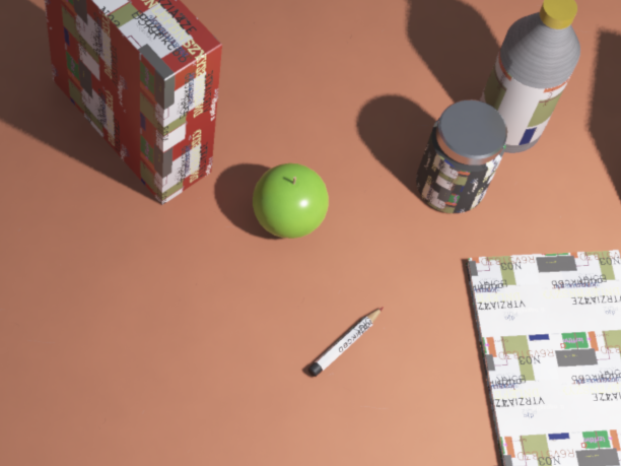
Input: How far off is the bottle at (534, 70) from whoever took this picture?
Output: 1210 millimetres
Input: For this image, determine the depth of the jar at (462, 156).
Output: 1199 millimetres
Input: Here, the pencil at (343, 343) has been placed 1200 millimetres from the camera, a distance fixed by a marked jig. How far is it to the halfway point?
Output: 600 millimetres
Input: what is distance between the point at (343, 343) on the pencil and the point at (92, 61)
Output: 338 millimetres
